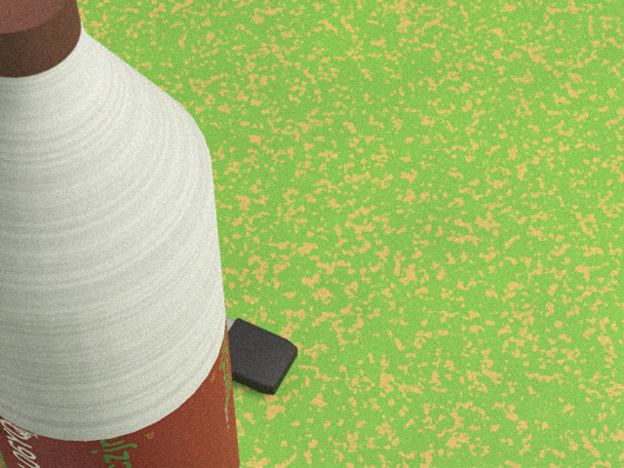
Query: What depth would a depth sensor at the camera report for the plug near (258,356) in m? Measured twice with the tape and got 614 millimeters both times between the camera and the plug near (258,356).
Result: 0.614 m.
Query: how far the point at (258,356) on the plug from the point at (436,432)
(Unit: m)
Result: ~0.086 m.
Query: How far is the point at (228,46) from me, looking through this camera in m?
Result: ~0.731 m.
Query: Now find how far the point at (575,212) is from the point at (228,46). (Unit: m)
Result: ~0.204 m.
